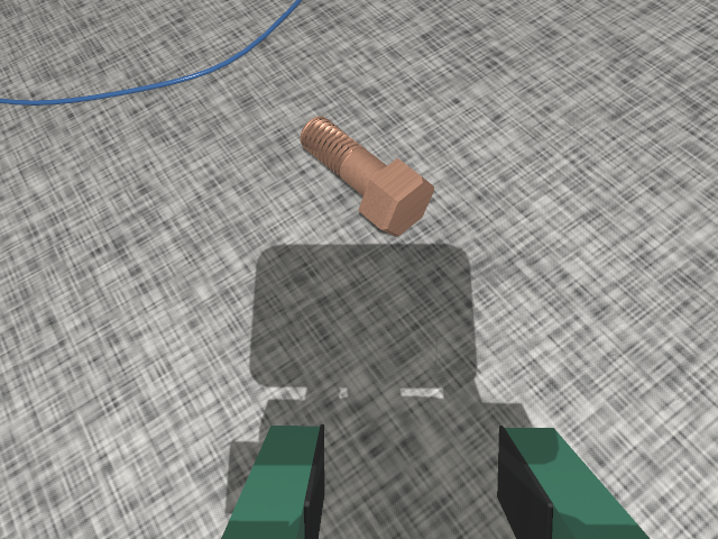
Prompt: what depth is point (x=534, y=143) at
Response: 31.7 centimetres.

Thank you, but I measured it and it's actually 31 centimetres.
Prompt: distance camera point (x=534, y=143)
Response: 31 centimetres.

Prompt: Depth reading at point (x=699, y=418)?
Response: 23.1 centimetres.

